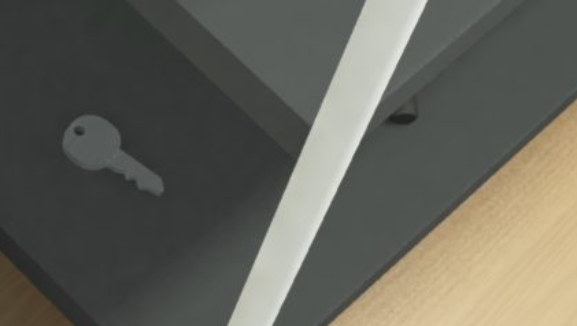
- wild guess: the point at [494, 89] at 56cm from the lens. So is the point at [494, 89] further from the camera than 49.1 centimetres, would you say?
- yes
